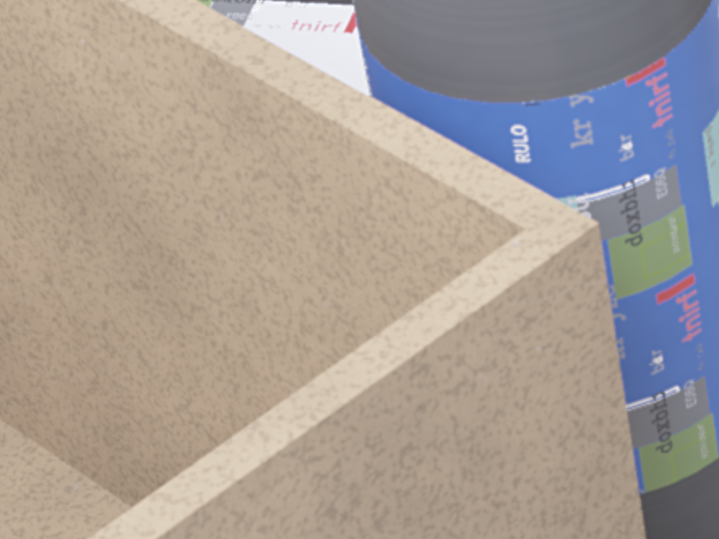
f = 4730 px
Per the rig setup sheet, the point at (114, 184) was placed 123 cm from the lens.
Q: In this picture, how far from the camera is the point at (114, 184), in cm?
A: 123 cm
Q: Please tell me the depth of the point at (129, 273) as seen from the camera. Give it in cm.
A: 125 cm
